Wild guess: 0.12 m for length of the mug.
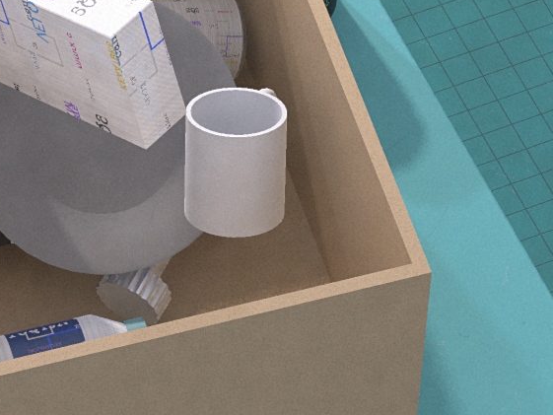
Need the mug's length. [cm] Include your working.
Depth ≈ 305.0 cm
Endpoints: (234, 237), (236, 88)
Apparent span = √((236 − 234)² + (237 − 88)²) = 149 px
Focal length ≈ 4610 px
Physical span = depth × apparent span ÷ focal length = 305.0 × 149 ÷ 4610 = 9.9 cm
